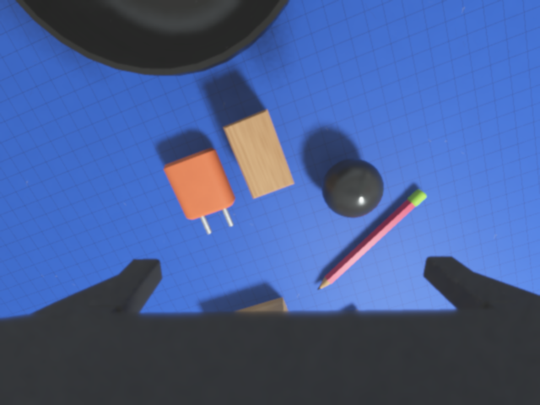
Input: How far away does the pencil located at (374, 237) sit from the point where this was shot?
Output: 214mm
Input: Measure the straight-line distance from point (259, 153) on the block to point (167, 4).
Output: 119mm
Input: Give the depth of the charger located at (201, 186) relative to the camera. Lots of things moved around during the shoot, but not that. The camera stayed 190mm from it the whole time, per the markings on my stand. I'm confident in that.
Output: 190mm
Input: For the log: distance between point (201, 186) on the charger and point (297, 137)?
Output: 81mm
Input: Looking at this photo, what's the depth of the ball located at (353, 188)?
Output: 169mm
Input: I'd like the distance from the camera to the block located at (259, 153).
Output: 165mm
